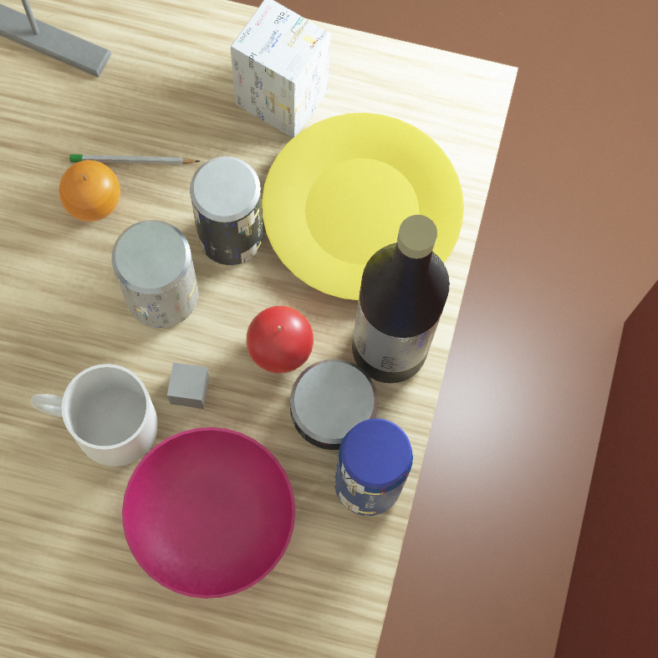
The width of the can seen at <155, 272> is 7.1 cm.
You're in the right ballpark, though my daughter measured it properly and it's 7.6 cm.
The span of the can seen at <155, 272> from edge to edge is 7.6 cm.
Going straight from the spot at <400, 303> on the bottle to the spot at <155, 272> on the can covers 26.4 cm.
